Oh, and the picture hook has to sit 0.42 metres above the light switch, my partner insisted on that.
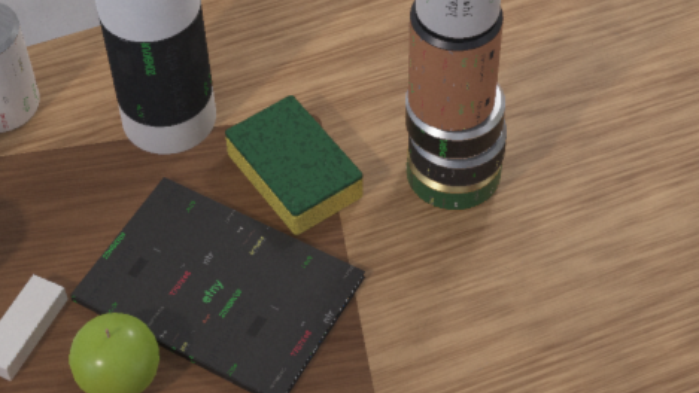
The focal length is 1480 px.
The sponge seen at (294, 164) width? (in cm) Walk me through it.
Distance from the camera ≈ 130.9 cm
Endpoints: (259, 192), (327, 136)
Apparent size = √((327 - 259)² + (192 - 136)²) = 88 px
True size = distance from the camera × apparent size / focal length = 130.9 × 88 / 1480 = 7.8 cm
